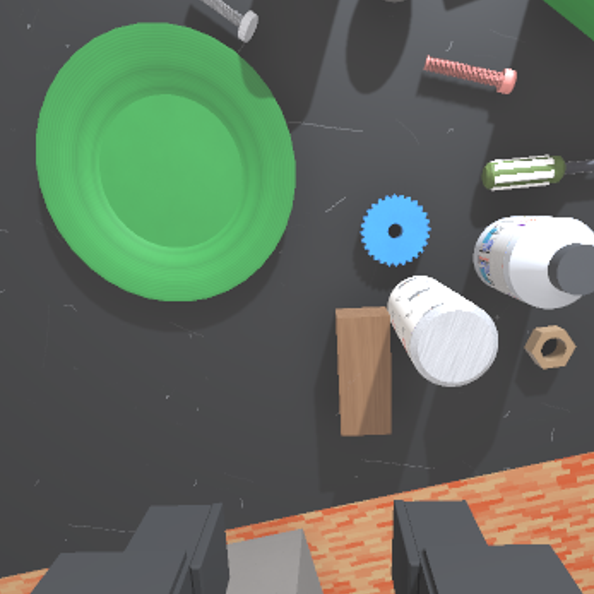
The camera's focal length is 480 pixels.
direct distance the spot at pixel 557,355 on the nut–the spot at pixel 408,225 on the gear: 17.3 centimetres
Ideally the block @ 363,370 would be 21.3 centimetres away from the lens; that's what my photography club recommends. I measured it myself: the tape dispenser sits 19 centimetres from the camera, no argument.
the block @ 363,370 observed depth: 38.2 centimetres
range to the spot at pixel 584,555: 130.2 centimetres
